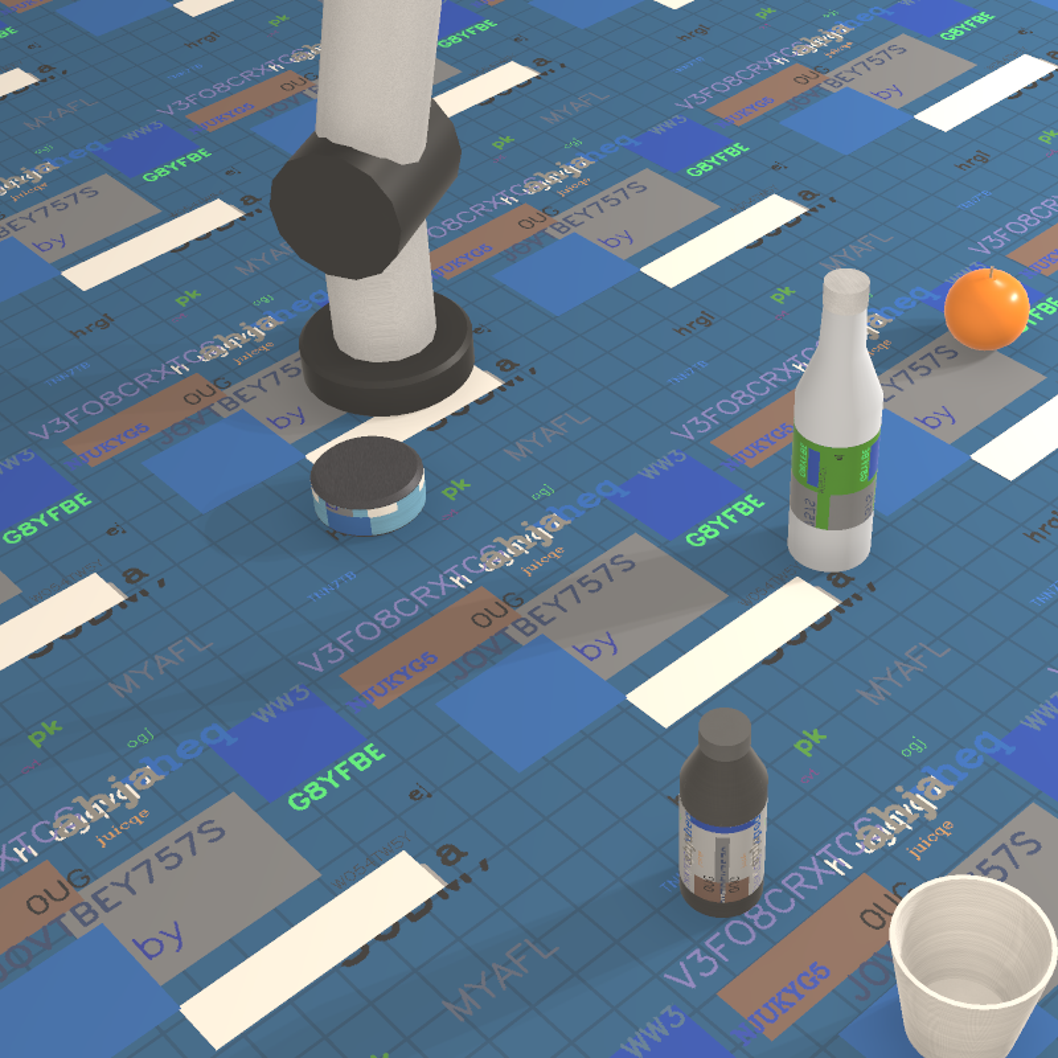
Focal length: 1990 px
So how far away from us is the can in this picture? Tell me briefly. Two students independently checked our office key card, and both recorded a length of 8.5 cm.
147.6 cm, roughly.
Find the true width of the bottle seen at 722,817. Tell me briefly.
Around 5 cm across.
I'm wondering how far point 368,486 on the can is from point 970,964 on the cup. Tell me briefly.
Around 57 cm, point to point.
